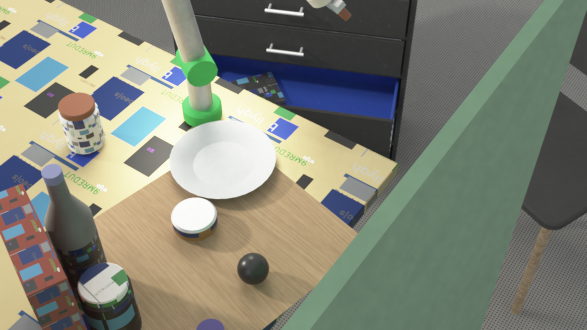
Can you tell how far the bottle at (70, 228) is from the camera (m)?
1.24 meters
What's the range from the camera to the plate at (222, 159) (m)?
1.6 meters
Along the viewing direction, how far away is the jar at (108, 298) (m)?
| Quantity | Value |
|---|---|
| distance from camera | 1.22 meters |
1.22 meters
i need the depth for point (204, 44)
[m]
2.52 meters
